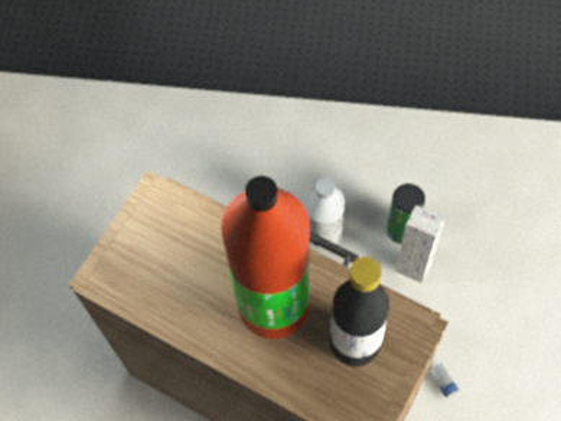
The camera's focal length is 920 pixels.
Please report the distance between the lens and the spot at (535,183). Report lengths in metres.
1.626
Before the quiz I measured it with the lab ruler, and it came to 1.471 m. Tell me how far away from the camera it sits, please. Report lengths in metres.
1.471
